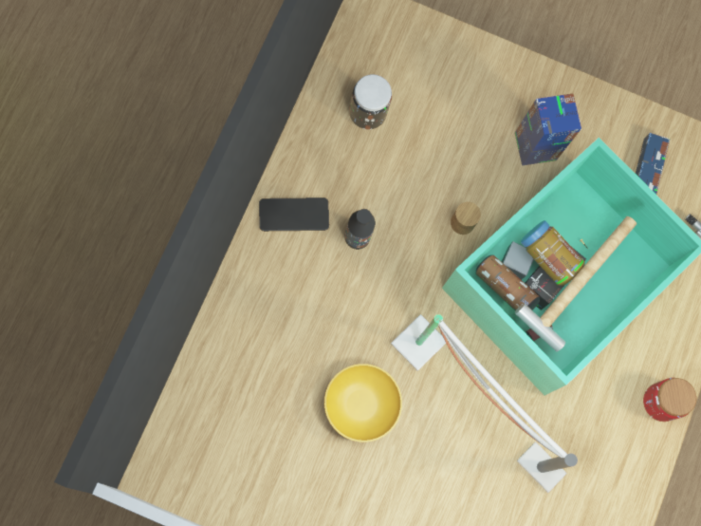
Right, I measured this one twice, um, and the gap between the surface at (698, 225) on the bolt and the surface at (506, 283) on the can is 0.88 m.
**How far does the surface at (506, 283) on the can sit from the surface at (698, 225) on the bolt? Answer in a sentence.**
As the crow flies, the surface at (698, 225) on the bolt to the surface at (506, 283) on the can is 0.88 m.

